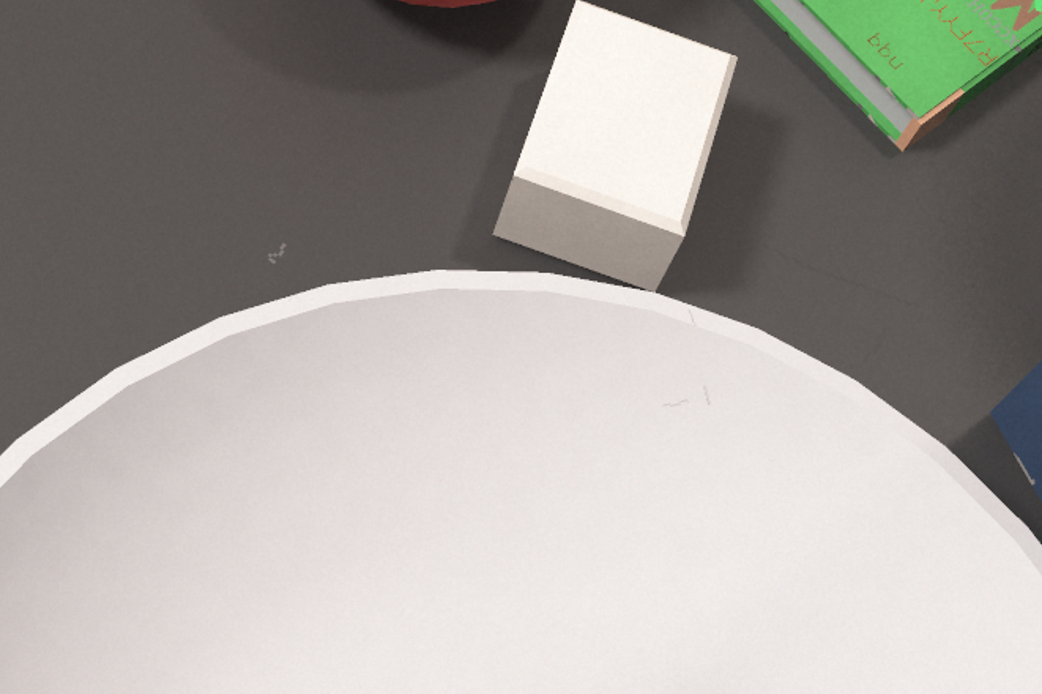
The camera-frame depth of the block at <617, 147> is 12.1 inches.
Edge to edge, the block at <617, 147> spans 1.1 inches.
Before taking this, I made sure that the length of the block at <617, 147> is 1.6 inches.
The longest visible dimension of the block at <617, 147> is 1.6 inches.
